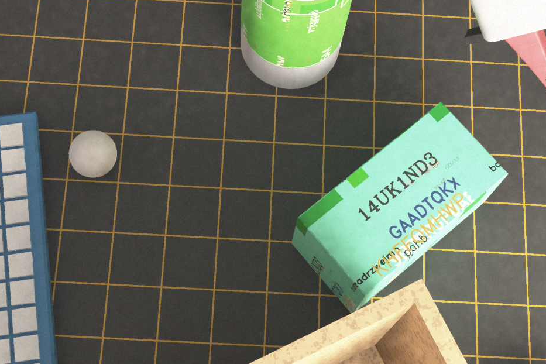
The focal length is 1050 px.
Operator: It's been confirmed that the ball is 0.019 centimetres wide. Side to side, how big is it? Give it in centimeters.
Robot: It looks closer to 3.3 centimetres, so I'd double-check that 0.019 centimetres.
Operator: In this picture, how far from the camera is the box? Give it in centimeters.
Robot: 69 centimetres.
